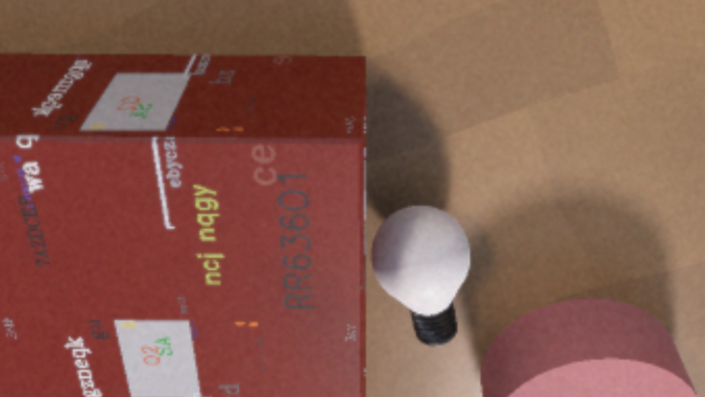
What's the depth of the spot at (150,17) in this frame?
18 cm
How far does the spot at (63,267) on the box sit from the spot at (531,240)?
11.8 cm
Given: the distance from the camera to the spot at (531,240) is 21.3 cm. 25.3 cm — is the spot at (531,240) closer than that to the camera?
yes
